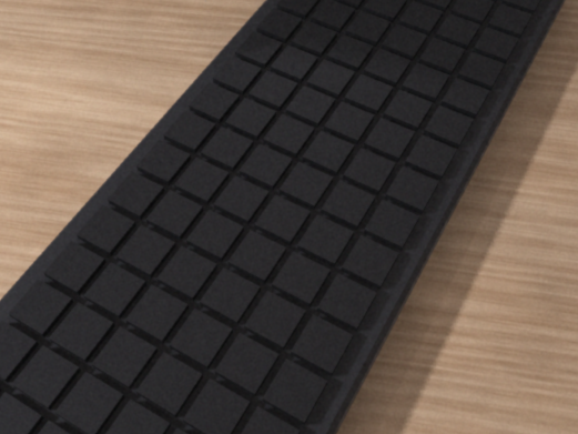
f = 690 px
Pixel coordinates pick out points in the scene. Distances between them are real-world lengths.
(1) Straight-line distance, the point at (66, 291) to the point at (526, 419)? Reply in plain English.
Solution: Between the point at (66, 291) and the point at (526, 419), the distance is 6.8in.
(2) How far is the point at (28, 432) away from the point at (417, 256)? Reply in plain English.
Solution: Measured point to point, the point at (28, 432) and the point at (417, 256) are 5.9in apart.
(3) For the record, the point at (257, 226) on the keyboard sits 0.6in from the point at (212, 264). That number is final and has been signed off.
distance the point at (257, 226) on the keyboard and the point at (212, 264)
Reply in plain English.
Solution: In the real scene, the point at (257, 226) on the keyboard and the point at (212, 264) are separated by 0.6in, point to point.
